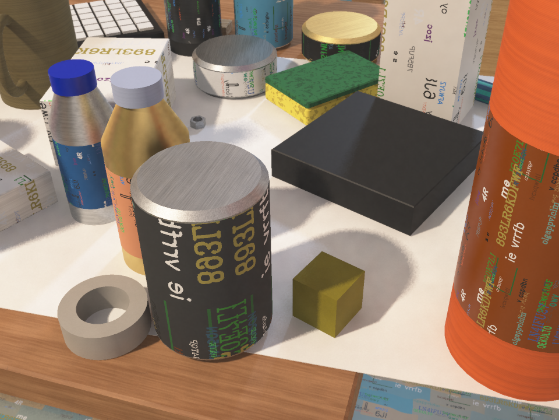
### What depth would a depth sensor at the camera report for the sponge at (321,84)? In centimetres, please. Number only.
62.4

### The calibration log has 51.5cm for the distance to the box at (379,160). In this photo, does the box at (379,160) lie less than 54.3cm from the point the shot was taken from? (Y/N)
Y

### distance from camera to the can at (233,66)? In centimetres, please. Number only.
63.4

